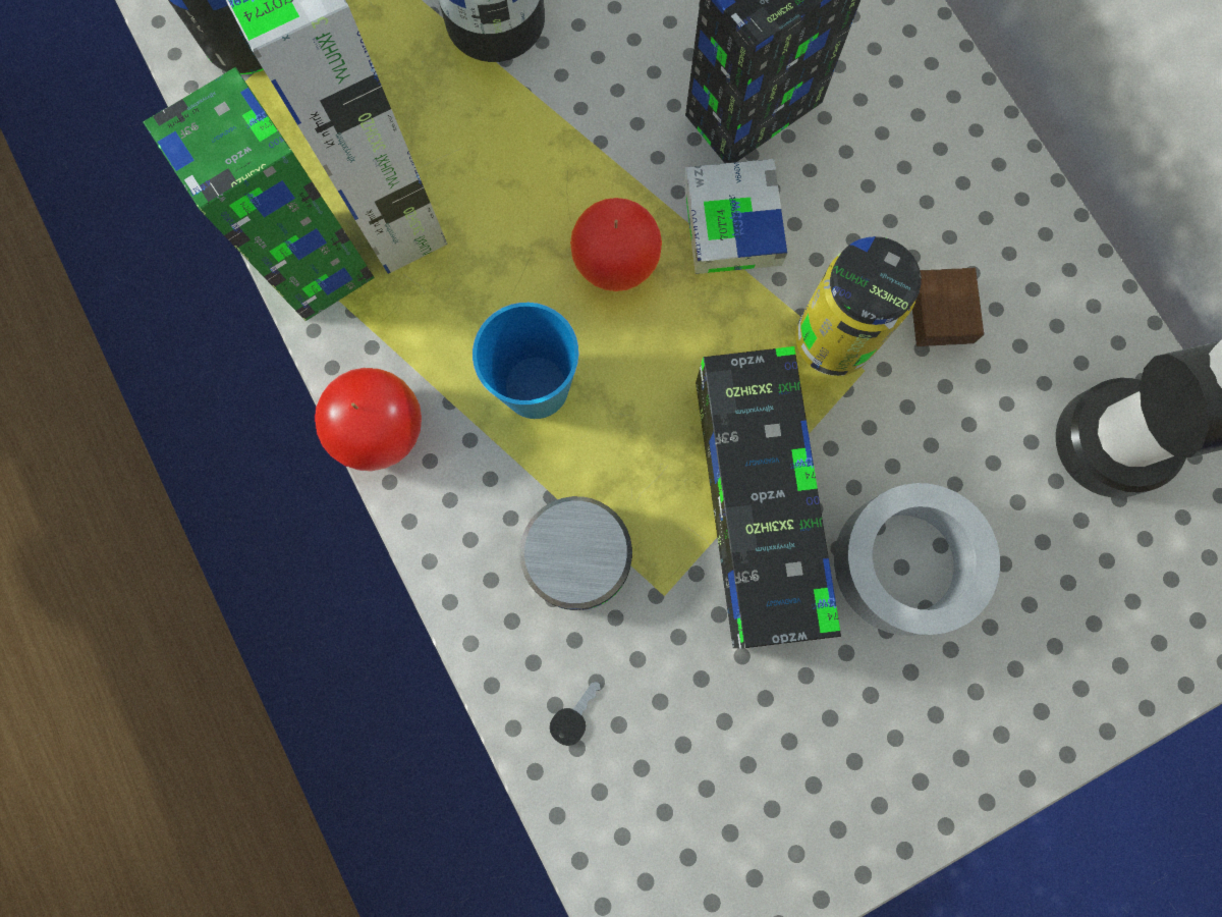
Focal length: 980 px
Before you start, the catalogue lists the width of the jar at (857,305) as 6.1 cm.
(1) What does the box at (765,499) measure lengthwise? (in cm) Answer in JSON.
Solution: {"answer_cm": 21}
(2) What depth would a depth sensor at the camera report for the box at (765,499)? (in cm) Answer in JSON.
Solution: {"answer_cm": 69.6}
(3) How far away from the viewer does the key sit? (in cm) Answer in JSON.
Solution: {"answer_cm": 73.4}
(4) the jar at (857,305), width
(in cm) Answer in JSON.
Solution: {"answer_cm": 6.1}
